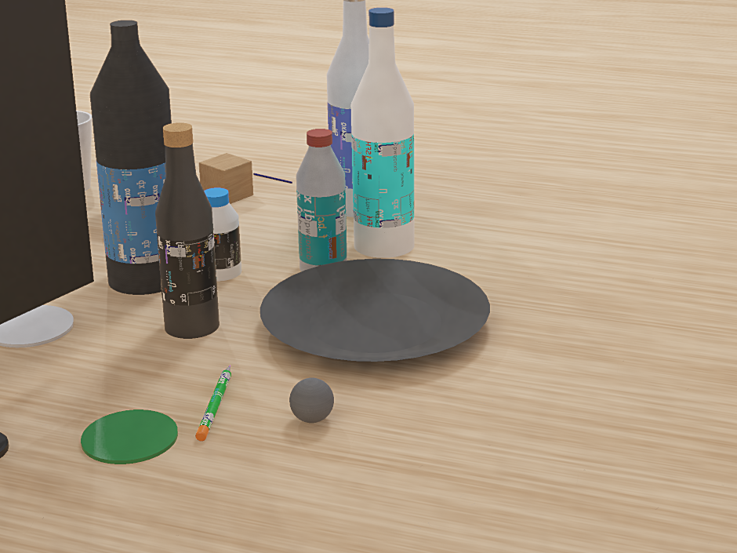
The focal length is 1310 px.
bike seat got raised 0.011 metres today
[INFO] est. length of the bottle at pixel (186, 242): 0.24 metres
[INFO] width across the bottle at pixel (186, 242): 0.06 metres
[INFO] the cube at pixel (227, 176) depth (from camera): 1.76 metres
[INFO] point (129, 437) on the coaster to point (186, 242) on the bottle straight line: 0.23 metres
